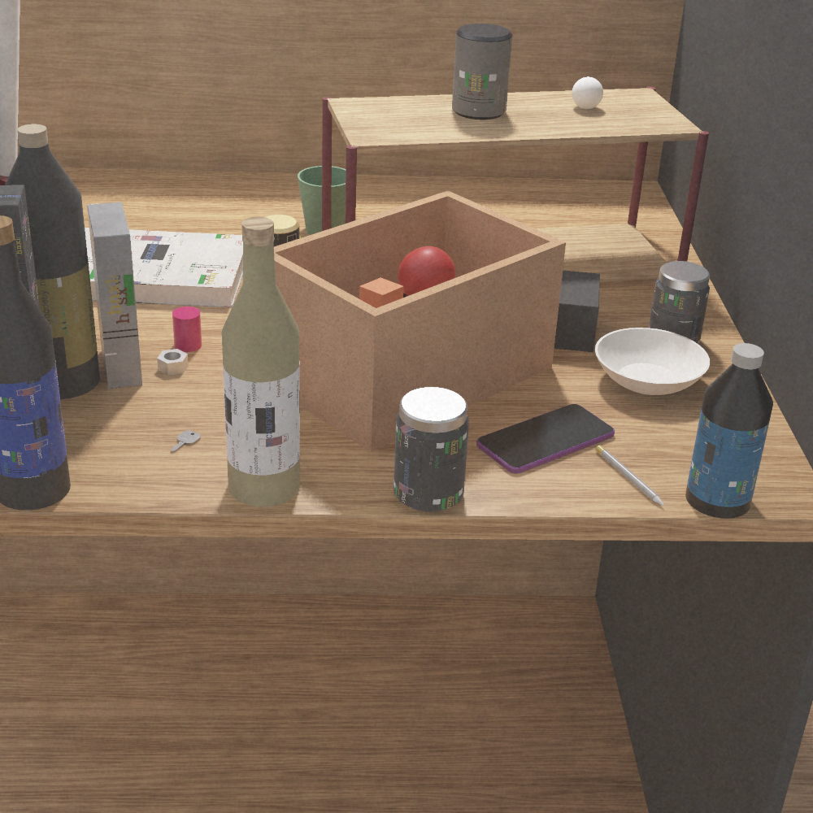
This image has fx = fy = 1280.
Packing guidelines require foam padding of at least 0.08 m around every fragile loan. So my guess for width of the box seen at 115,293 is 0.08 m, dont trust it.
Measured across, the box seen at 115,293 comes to 0.04 m.
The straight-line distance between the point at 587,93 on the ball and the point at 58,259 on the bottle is 0.76 m.
